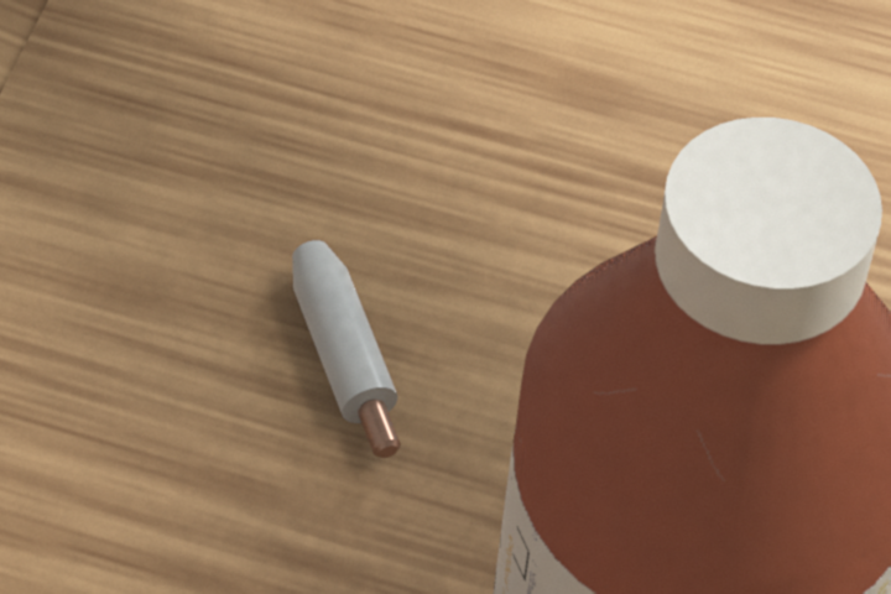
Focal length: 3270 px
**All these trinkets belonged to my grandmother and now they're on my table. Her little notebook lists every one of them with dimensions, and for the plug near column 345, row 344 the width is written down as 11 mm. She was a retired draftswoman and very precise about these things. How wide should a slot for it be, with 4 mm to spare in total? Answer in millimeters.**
15 mm.

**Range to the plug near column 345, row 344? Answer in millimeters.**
Approximately 644 mm.

